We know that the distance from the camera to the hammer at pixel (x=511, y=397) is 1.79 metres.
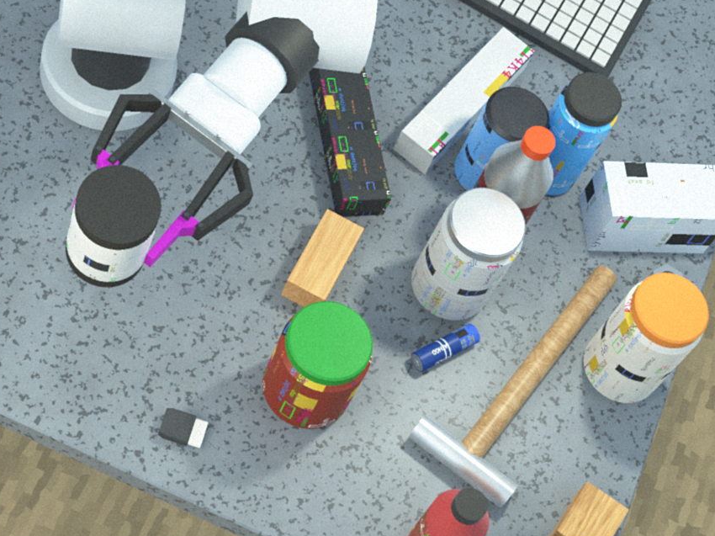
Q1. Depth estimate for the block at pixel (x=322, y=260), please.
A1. That's 1.8 metres.

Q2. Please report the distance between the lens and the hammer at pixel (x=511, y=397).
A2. Based on your figure, 1.79 metres.

